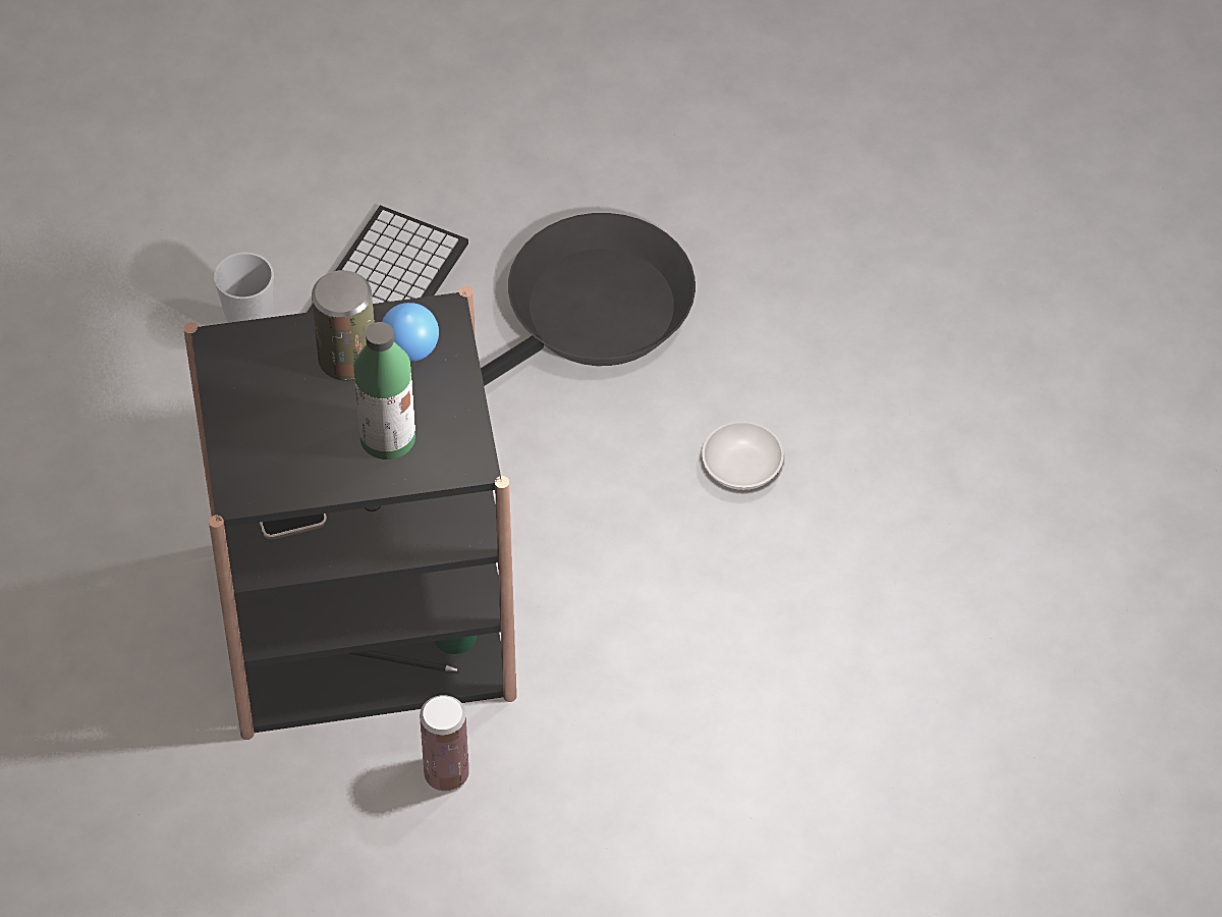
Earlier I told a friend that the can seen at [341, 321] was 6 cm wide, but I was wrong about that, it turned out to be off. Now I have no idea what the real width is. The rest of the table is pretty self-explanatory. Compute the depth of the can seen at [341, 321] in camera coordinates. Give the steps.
Actual size ≈ 6.5 cm
Edge pixels: (314, 328), (373, 322)
Size in the image = √((373 − 314)² + (328 − 322)²) = 59 px
Focal length ≈ 3700 px
Depth = focal length × actual size ÷ size in the image = 3700 × 6.5 ÷ 59 = 407.6 cm
